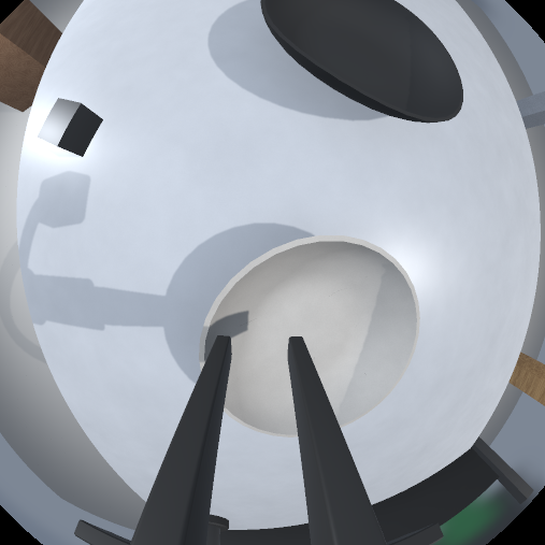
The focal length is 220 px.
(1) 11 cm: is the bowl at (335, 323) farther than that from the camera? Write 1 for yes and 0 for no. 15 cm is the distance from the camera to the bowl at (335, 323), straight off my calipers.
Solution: 1
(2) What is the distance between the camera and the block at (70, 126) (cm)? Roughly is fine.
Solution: The camera sees the block at (70, 126) at a depth of 8 cm.
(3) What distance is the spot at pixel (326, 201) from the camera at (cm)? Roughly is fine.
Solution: Measured from the camera, the spot at pixel (326, 201) is 14 cm away.
